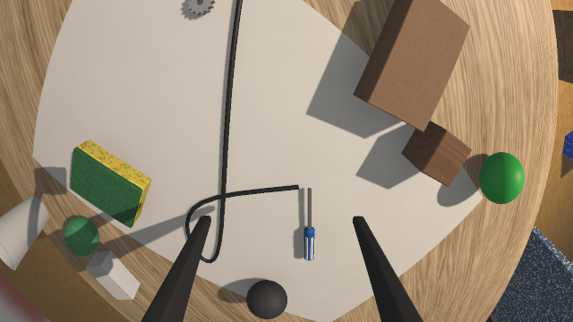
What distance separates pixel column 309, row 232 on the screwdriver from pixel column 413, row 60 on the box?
20.5 cm

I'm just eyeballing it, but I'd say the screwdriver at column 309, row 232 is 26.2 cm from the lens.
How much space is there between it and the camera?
26.9 cm

